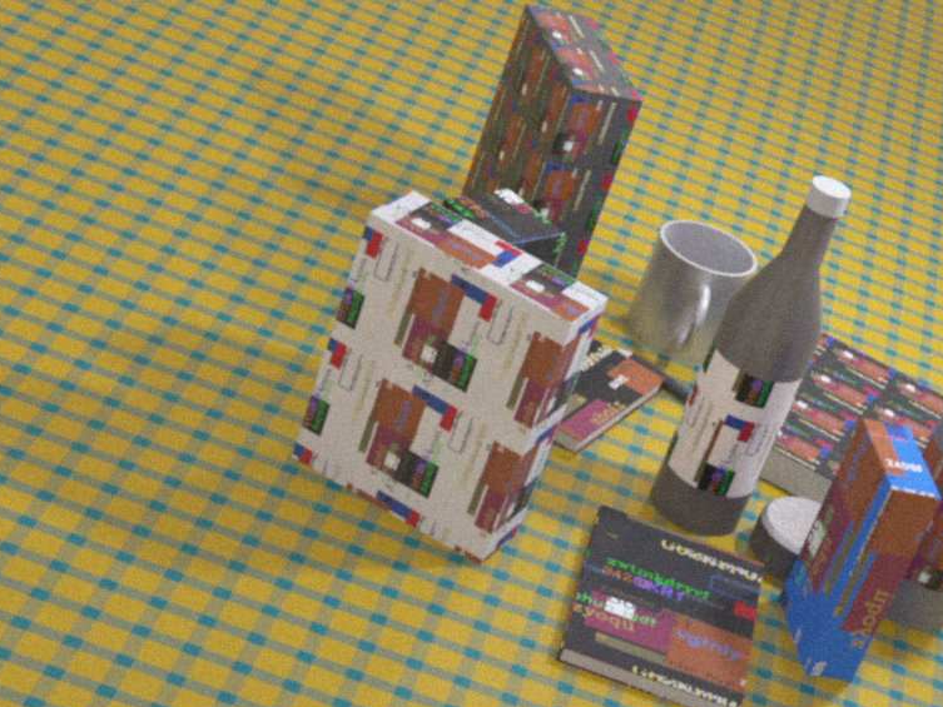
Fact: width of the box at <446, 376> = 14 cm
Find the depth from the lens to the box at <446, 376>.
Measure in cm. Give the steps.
Physical size = 14.0 cm (as stated)
Opposite edges: (330, 333), (558, 421)
Apparent size = √((558 − 330)² + (421 − 333)²) = 244 px
Focal length ≈ 2410 px
Depth = focal length × physical size ÷ apparent size = 2410 × 14.0 ÷ 244 = 138.3 cm
